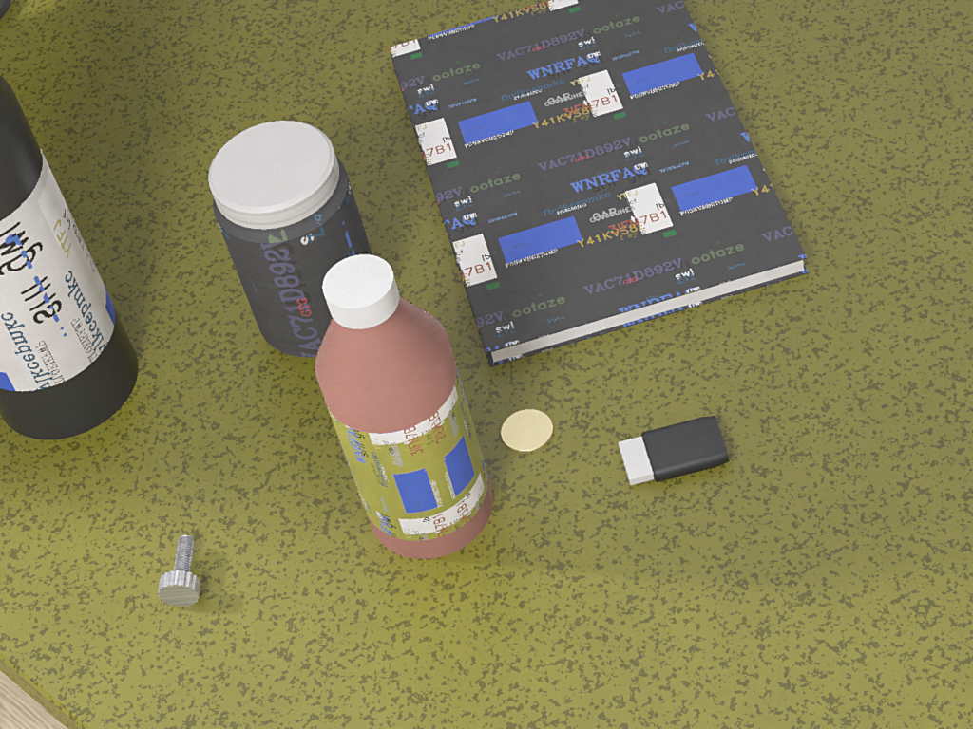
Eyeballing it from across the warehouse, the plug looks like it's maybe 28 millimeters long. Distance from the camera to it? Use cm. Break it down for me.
Physical span ≈ 4.7 cm
Endpoints: (624, 463), (722, 438)
Span in pixels = √((722 - 624)² + (463 - 438)²) = 101 px
Focal length ≈ 2080 px
Distance from the camera = focal length × physical span / span in pixels = 2080 × 4.7 / 101 = 96.8 cm
